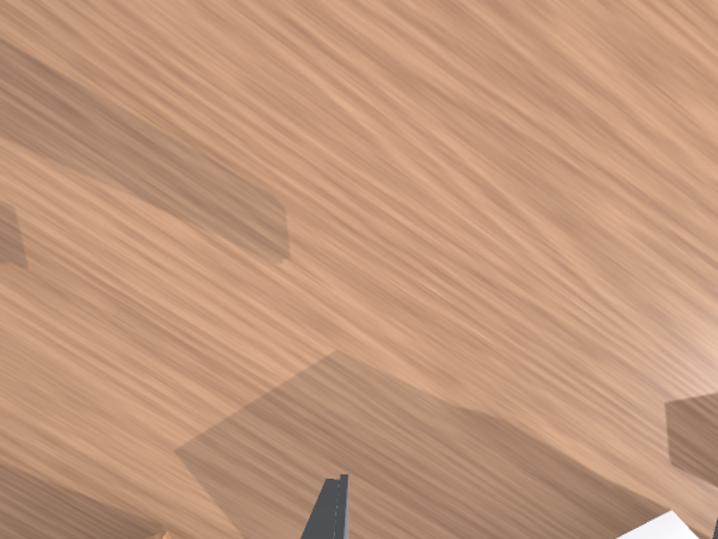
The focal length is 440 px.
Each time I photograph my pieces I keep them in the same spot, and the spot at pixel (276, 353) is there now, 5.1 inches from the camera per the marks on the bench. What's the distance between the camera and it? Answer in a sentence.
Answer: The depth is 5.1 inches.
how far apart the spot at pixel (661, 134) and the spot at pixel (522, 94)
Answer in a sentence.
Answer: I get 1.5 inches.
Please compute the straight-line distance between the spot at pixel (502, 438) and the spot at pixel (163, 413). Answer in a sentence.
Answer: I get 4.1 inches.
